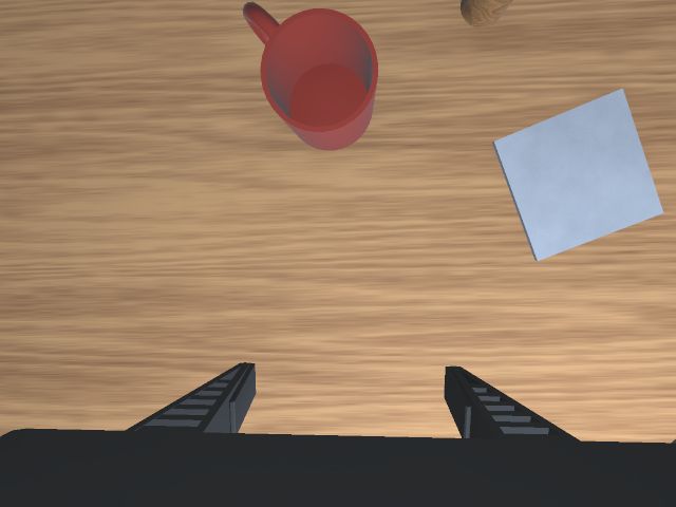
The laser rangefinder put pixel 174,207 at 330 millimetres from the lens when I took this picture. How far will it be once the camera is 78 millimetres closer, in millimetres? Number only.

252

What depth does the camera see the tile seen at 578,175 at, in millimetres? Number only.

307

